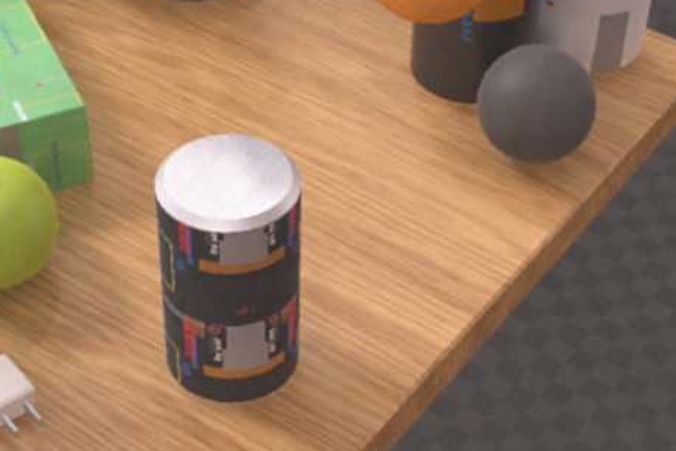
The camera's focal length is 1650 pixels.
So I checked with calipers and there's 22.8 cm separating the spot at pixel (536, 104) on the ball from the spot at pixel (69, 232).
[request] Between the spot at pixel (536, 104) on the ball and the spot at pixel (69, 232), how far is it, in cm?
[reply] 22.8 cm.
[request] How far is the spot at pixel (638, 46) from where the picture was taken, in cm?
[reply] ~87.5 cm.
